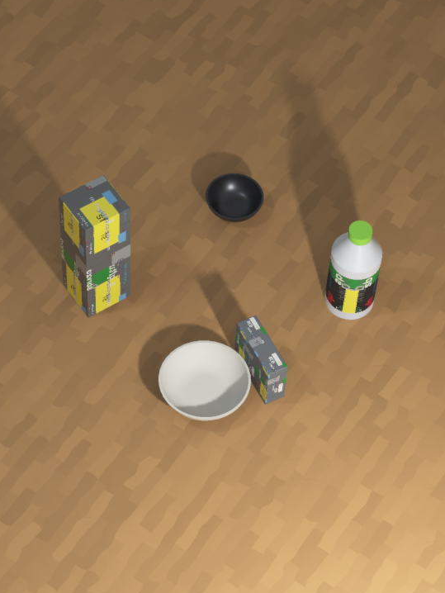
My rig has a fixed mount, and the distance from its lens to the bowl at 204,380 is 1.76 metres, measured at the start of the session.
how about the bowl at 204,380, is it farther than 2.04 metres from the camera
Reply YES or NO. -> NO
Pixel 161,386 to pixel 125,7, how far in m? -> 0.49
